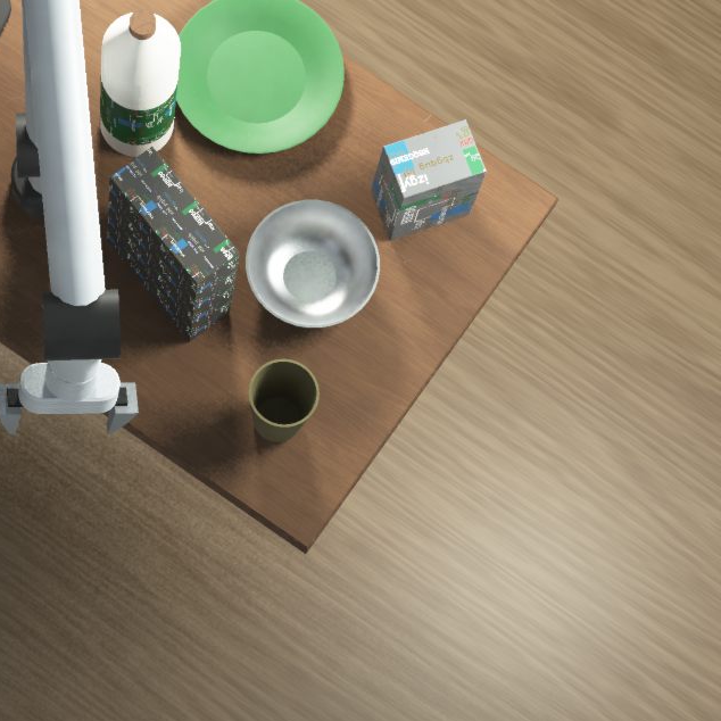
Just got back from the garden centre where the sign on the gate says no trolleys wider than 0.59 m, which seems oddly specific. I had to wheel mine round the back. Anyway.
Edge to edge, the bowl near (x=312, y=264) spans 0.15 m.
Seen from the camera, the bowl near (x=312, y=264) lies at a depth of 3.65 m.
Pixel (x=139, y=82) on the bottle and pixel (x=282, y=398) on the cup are 0.42 m apart.
